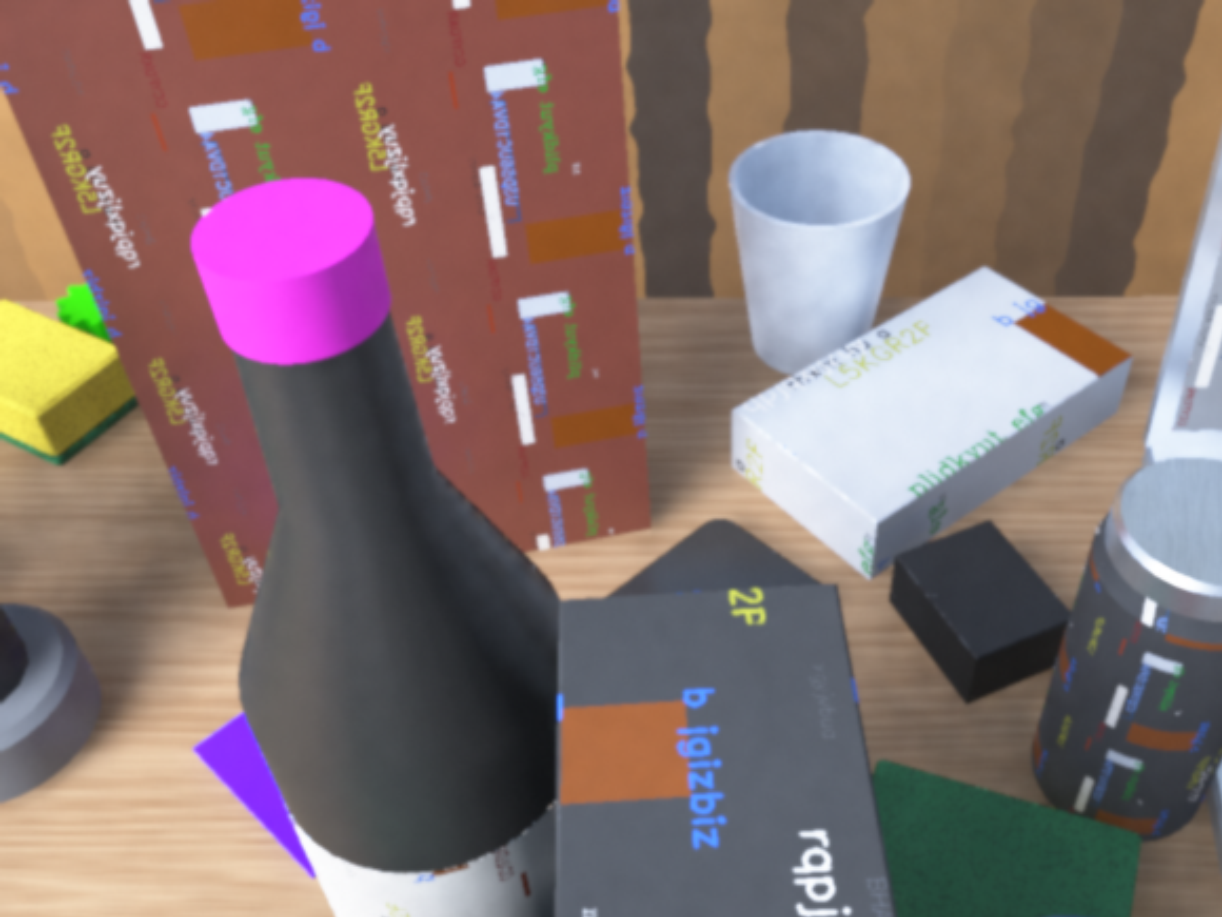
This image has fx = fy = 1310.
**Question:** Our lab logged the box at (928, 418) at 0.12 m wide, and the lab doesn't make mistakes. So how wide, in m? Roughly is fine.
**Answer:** 0.12 m

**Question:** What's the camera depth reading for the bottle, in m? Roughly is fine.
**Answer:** about 0.32 m

